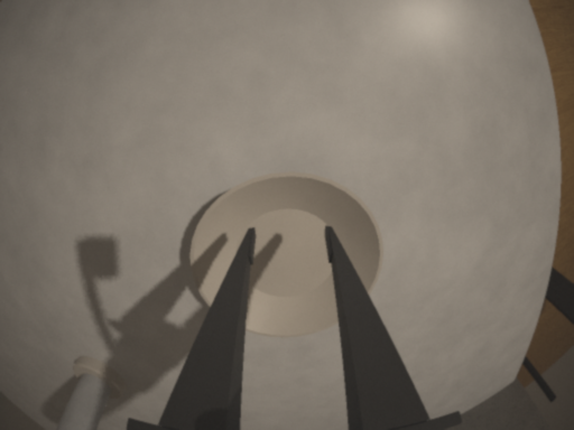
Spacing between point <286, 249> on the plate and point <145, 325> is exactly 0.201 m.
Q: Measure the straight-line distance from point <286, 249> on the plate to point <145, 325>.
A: 0.201 m
